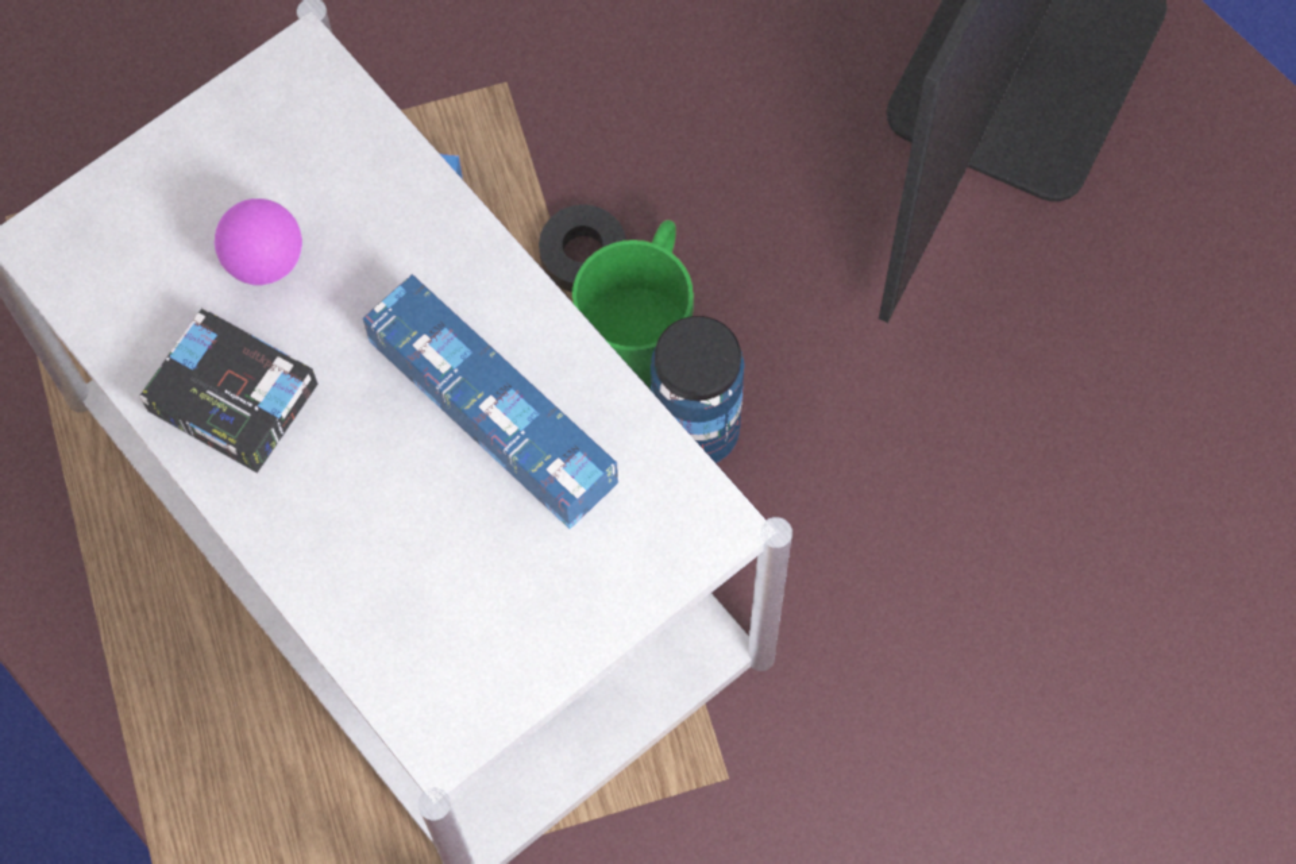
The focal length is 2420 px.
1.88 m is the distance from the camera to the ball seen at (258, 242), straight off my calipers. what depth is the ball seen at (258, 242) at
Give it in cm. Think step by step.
Depth = 188.0 cm (your figure)
Answer: 188.0 cm
